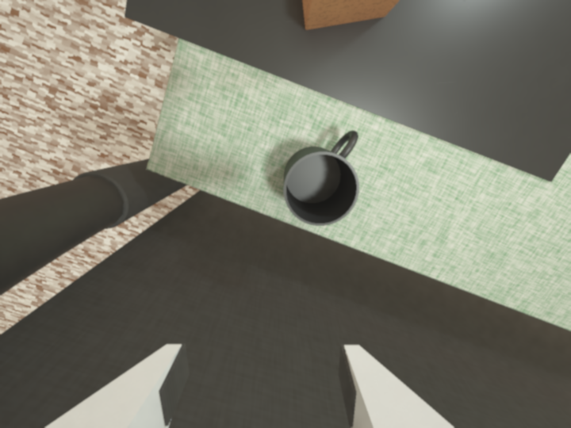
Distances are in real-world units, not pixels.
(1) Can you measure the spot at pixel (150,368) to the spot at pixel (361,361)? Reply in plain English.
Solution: roughly 0.08 m
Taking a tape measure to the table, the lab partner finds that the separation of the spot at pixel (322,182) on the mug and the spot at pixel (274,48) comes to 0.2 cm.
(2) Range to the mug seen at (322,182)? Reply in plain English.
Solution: I'd estimate 0.409 m.
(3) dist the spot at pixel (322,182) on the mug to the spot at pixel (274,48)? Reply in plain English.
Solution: I think there's been a mix-up: it looks like 0.195 m, not 0.2 cm.
